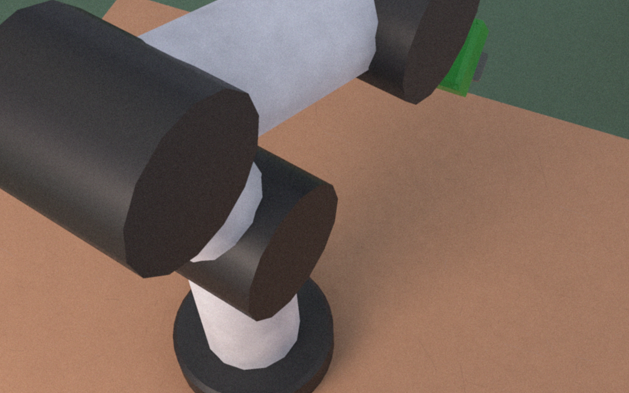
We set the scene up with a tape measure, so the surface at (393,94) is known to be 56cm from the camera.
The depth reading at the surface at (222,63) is 45.2cm.
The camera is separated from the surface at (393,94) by 56cm.
